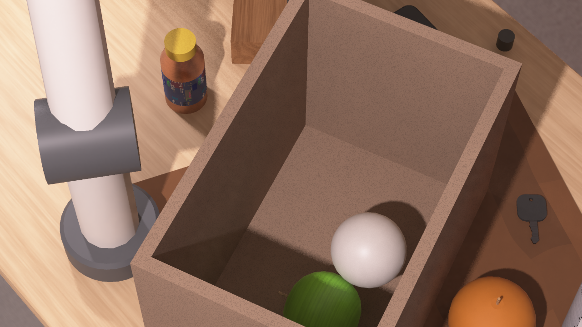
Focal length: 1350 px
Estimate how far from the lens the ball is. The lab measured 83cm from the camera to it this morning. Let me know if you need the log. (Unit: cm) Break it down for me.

Depth = 83.0 cm (given)
There's nothing to calculate: the depth is 83.0 cm.
